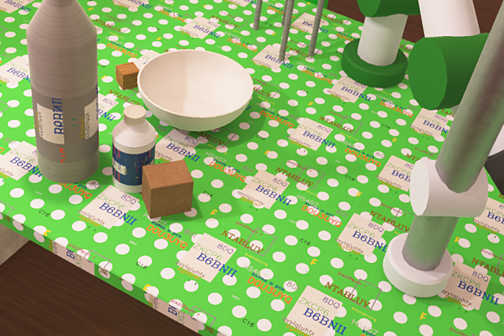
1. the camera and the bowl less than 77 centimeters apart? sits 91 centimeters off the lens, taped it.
No.
